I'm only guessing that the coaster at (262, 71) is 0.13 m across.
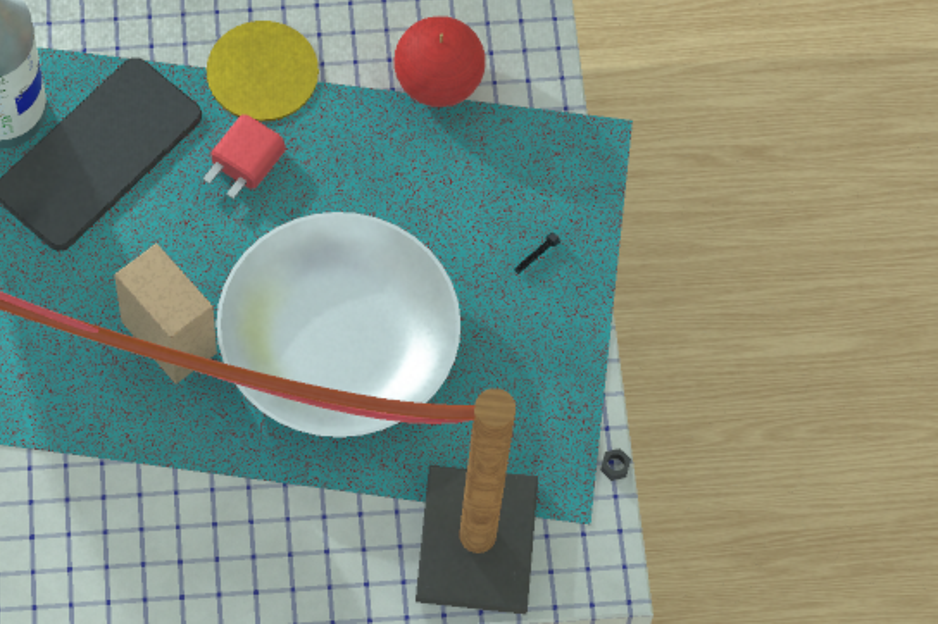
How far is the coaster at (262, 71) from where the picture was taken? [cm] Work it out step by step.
Actual size ≈ 8.5 cm
Endpoints: (207, 71), (318, 71)
Apparent size = 318 − 207 = 111 px
Focal length ≈ 2960 px
Distance = focal length × actual size ÷ apparent size = 2960 × 8.5 ÷ 111 = 226.7 cm
